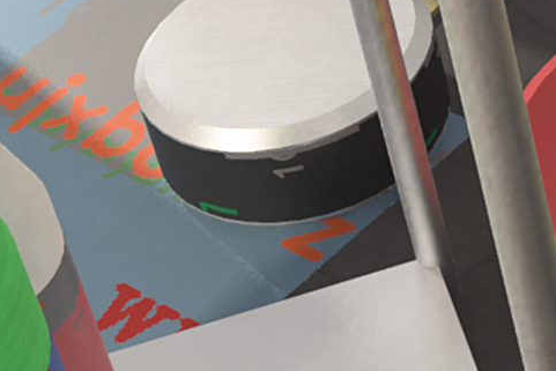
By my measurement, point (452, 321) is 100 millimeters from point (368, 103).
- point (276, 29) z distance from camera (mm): 1009
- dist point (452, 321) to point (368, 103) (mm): 100
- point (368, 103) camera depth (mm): 967
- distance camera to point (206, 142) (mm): 973
